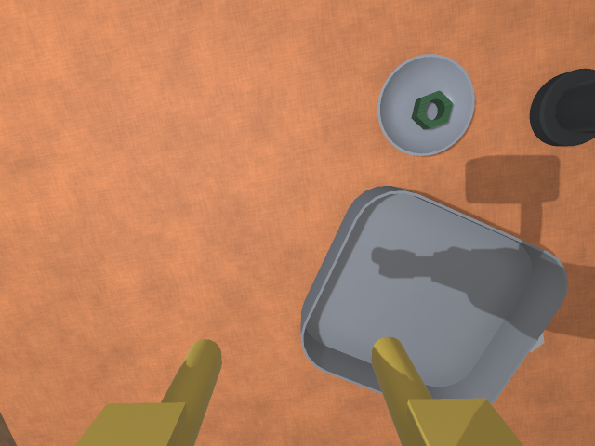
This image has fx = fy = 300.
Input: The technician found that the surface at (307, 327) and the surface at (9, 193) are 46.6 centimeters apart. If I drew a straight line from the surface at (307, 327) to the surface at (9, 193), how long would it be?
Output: 46.6 centimeters.
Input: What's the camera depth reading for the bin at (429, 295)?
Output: 44.2 centimeters.
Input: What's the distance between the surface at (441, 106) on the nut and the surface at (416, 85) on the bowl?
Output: 4 centimeters.
